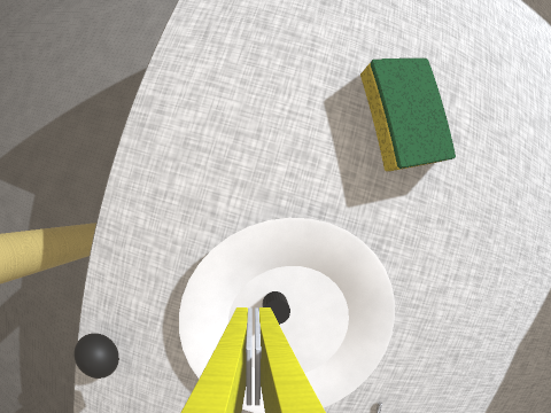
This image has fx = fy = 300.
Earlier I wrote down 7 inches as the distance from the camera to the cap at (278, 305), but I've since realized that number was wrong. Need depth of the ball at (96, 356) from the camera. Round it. 8 inches or so.
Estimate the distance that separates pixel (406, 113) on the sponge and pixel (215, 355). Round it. It's about 9 inches.
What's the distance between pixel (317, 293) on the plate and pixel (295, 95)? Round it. Somewhere around 7 inches.
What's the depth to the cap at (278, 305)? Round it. Estimated at 9 inches.
